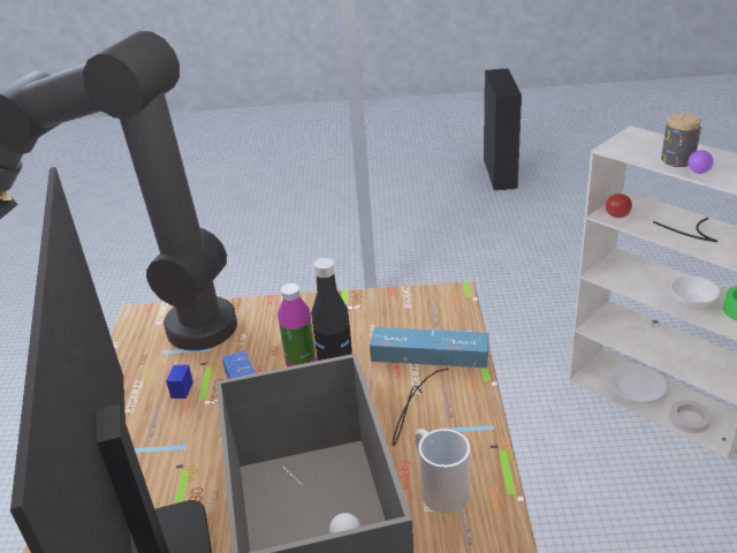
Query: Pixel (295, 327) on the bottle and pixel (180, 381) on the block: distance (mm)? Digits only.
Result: 209
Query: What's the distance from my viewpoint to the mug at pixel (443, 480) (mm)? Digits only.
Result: 1042
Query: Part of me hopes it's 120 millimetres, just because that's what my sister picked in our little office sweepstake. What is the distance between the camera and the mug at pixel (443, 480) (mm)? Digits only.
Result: 1042
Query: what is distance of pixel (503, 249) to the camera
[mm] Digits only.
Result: 3138
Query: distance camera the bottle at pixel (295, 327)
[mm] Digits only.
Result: 1294
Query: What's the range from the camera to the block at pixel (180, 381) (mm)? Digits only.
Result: 1288
